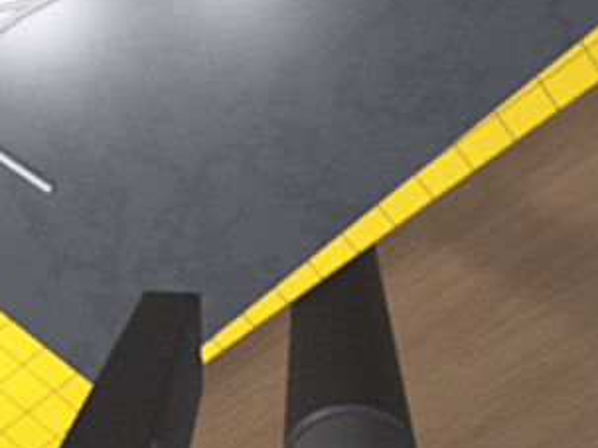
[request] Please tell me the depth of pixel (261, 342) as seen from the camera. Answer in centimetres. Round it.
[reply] 120
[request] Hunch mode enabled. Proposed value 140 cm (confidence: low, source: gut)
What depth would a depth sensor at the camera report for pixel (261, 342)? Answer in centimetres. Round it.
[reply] 120
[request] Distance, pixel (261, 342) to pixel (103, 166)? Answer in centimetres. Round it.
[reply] 87
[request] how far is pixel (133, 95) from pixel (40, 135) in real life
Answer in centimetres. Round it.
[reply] 6
